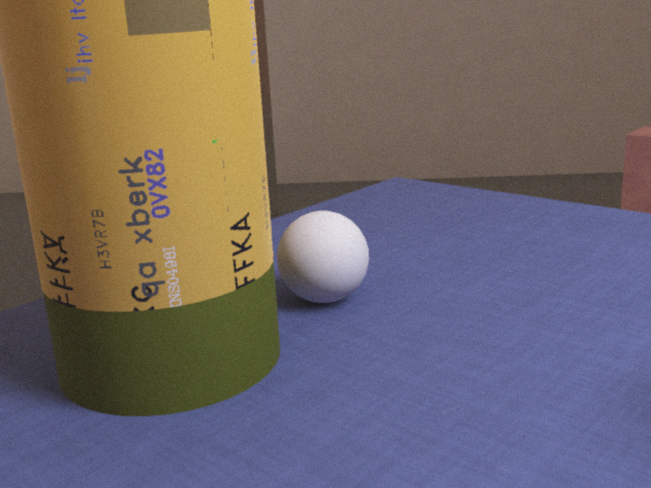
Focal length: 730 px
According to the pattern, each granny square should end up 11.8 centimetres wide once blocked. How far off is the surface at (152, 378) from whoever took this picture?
Close to 25.3 centimetres.
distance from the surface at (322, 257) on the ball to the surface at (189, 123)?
Just about 10.7 centimetres.
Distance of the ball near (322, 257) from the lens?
Its depth is about 32.1 centimetres.
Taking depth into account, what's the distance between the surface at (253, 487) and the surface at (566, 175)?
~350.4 centimetres
